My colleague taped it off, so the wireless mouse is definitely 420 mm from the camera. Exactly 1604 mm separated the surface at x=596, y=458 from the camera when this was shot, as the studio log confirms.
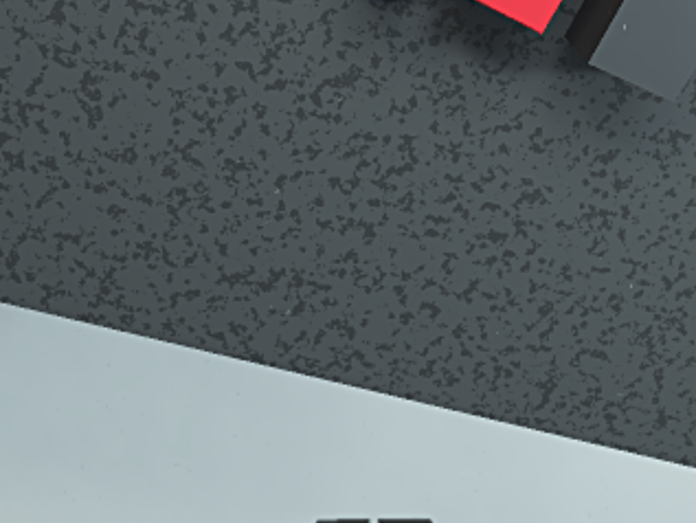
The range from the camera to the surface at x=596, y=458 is 1604 mm.
